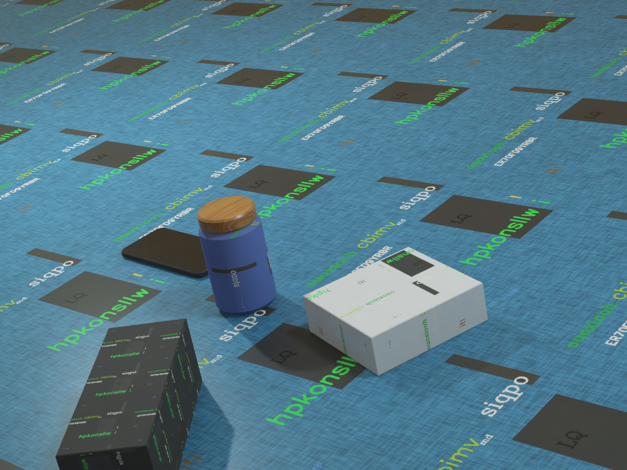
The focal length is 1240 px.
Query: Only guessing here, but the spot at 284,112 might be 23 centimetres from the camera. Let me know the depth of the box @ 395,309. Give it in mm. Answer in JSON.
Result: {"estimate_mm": 1153}
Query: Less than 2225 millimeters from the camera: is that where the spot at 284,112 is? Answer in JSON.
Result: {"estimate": true}
